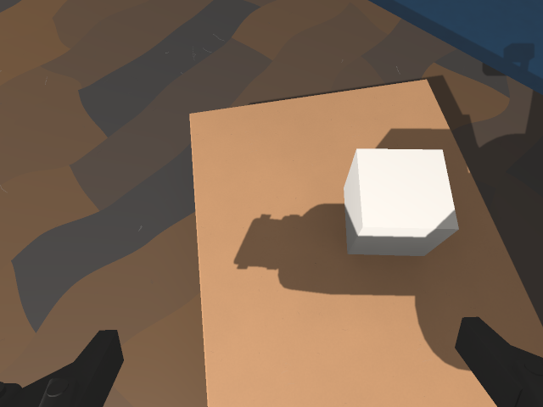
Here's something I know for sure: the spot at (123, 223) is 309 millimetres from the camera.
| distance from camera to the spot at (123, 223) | 309 millimetres. |
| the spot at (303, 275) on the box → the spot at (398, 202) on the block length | 77 millimetres. |
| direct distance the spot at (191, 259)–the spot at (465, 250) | 209 millimetres. |
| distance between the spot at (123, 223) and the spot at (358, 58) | 306 millimetres. |
